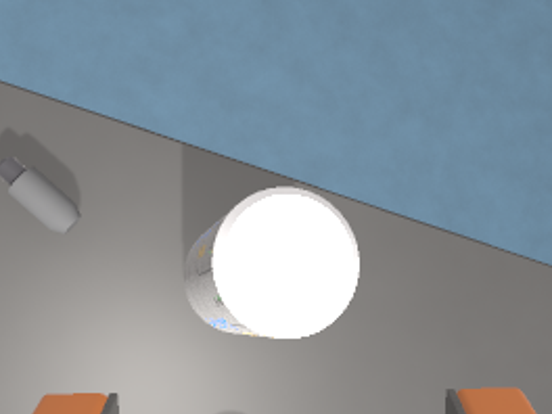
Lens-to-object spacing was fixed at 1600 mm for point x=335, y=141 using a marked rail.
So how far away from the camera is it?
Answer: 1600 mm.
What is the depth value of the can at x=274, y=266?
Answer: 379 mm.
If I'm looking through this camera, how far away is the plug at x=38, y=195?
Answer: 481 mm.
